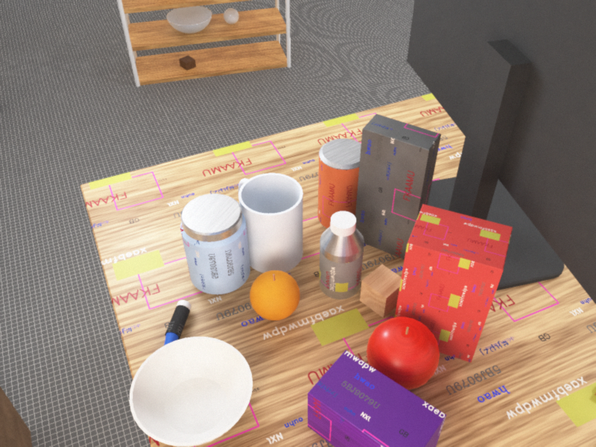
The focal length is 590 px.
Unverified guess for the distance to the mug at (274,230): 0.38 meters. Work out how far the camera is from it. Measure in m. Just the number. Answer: 0.733
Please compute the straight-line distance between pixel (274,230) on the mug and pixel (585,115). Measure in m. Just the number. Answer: 0.365
